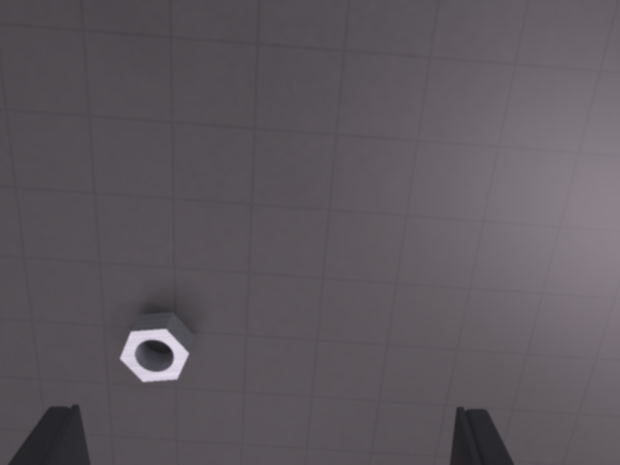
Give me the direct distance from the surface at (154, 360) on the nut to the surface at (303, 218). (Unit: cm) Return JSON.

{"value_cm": 9.3}

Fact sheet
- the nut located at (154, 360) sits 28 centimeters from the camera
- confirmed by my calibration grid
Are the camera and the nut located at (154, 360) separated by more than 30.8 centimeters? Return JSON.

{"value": false}

